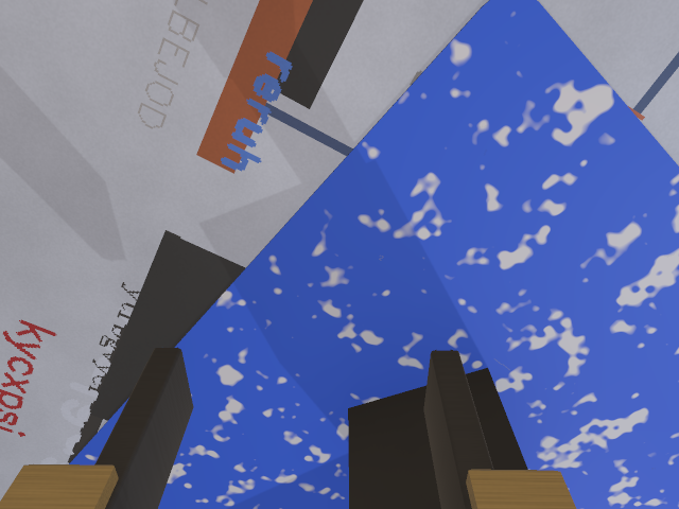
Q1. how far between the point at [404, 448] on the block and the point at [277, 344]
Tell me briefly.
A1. Around 52 millimeters, point to point.

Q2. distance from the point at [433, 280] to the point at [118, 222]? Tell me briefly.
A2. They're about 95 millimeters apart.

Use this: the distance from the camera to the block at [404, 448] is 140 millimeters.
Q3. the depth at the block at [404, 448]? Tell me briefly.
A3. It's 140 millimeters away.

